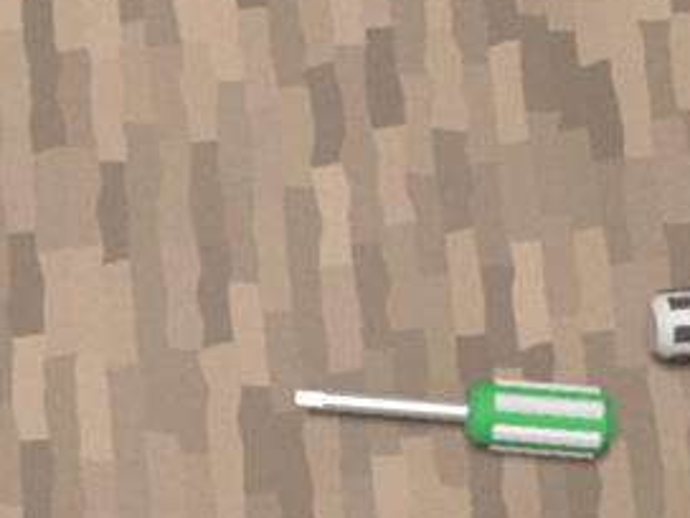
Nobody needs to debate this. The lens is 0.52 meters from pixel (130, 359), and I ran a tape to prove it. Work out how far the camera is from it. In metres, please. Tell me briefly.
0.52 meters.
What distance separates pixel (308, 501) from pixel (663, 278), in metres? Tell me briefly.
It comes to 0.201 meters.
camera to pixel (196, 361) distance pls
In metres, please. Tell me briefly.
Depth: 0.518 meters.
